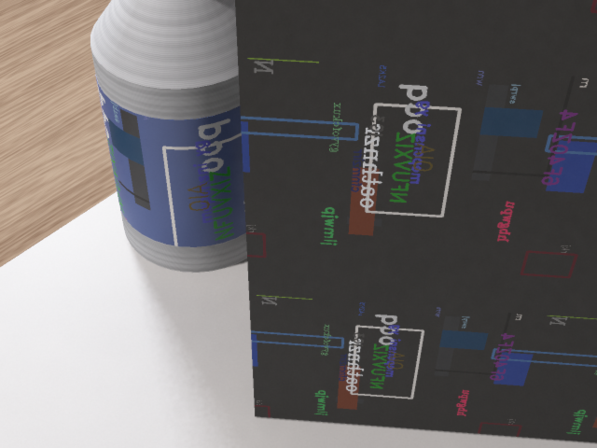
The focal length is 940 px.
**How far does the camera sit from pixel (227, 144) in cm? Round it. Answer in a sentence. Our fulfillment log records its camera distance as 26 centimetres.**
Pixel (227, 144) is at a depth of 26 centimetres.

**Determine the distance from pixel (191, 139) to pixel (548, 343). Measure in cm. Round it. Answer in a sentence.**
Taking depth into account, pixel (191, 139) and pixel (548, 343) are 11 centimetres apart.

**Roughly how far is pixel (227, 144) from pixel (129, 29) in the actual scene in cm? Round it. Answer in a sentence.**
The vector from pixel (227, 144) to pixel (129, 29) has a length of 4 centimetres.

